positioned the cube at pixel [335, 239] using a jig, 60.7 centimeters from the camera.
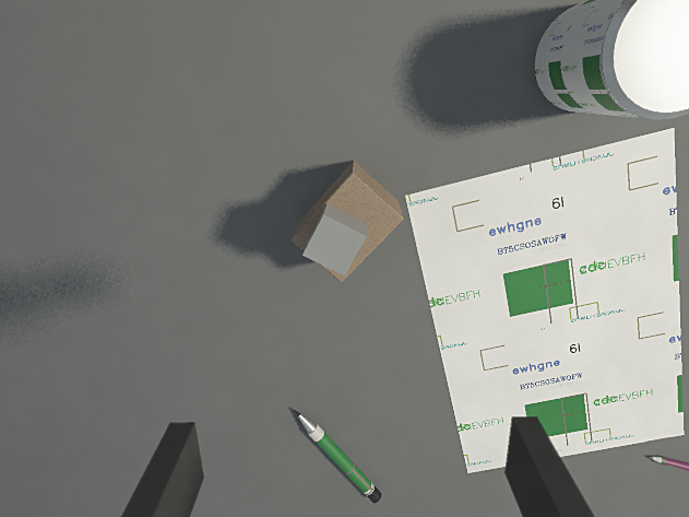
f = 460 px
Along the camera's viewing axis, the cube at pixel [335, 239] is 60.7 centimeters out.
